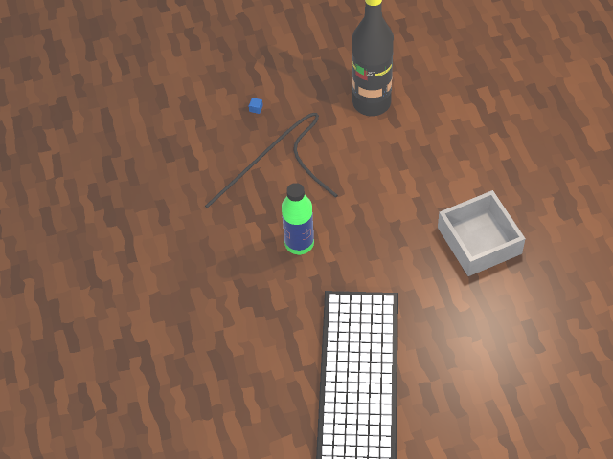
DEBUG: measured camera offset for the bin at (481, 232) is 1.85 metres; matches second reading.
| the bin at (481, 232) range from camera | 1.85 metres. |
